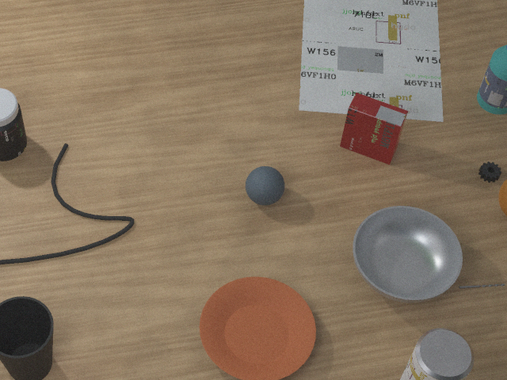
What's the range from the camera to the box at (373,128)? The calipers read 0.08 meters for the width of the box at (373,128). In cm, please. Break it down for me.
Physical span = 8.0 cm (as stated)
Opposite edges: (346, 119), (399, 138)
Span in the image = sqrt((399 - 346)**2 + (138 - 119)**2) = 56 px
Focal length ~ 1030 px
Depth = focal length * physical span / span in the image = 1030 * 8.0 / 56 = 147.1 cm
